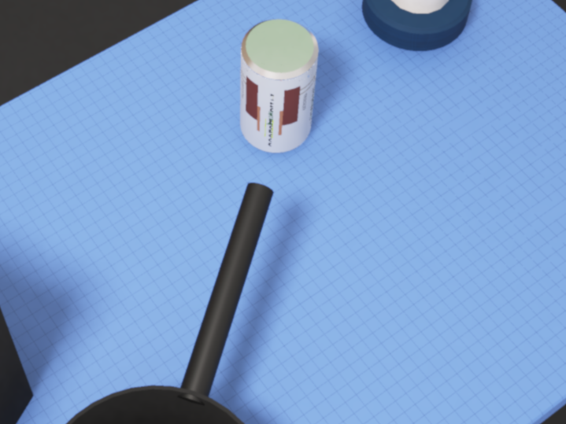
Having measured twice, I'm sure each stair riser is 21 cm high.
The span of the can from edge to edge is 6 cm.
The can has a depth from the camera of 97 cm.
